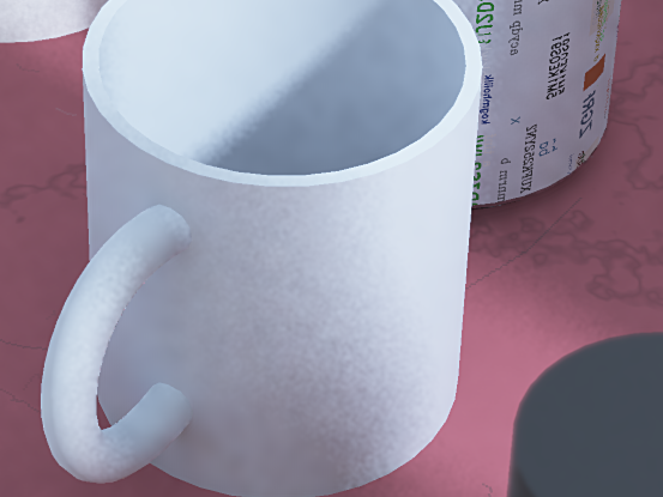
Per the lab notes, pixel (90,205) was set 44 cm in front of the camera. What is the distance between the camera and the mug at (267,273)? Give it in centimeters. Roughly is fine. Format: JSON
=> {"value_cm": 42}
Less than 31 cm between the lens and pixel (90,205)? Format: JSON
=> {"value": false}
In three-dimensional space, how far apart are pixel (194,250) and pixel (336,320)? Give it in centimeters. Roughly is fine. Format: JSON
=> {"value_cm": 2}
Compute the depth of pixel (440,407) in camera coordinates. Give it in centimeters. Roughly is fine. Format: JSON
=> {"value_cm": 46}
